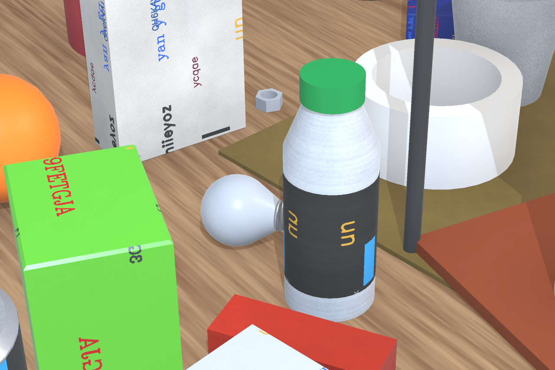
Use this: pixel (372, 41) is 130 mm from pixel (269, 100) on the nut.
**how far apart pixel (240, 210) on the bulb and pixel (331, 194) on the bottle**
approximately 86 mm

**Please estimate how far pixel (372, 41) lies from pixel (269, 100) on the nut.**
130 mm

